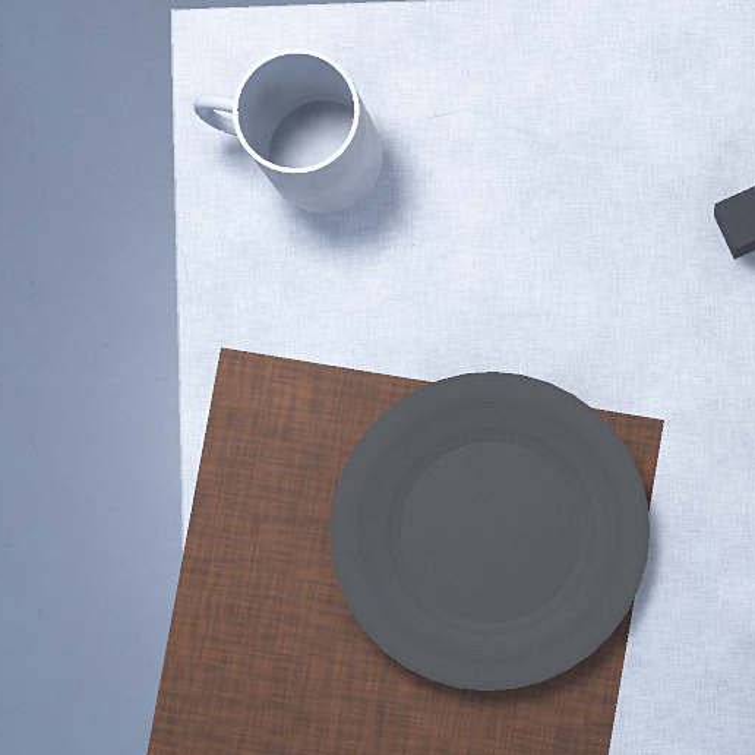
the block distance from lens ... 1.39 m.
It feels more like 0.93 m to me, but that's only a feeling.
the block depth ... 1.39 m.
